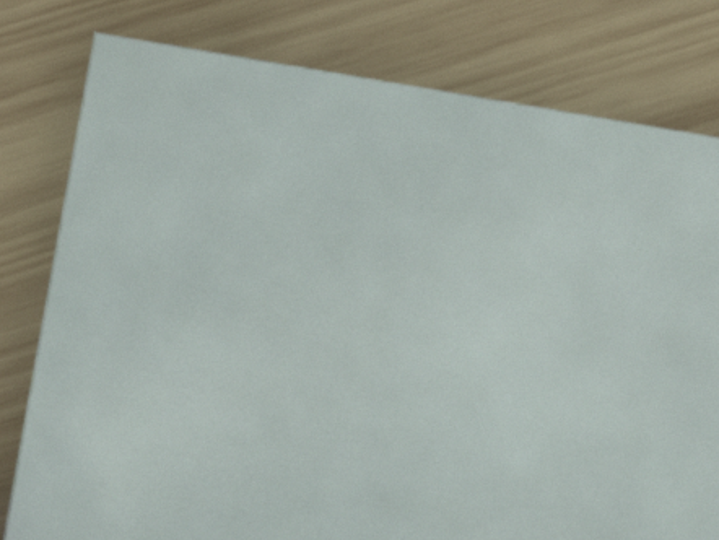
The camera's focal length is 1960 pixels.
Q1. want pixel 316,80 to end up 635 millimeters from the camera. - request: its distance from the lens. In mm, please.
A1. 538 millimeters

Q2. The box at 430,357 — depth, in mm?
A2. 525 millimeters

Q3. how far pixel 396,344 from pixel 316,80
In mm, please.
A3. 76 millimeters

